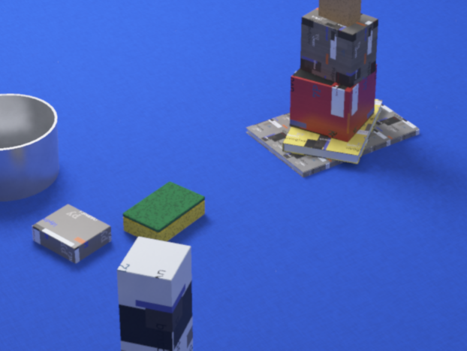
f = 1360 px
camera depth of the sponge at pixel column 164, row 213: 6.6ft.
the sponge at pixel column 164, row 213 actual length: 0.4ft.
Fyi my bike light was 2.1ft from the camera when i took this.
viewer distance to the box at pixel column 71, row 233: 6.5ft.
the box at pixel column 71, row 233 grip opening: 0.3ft.
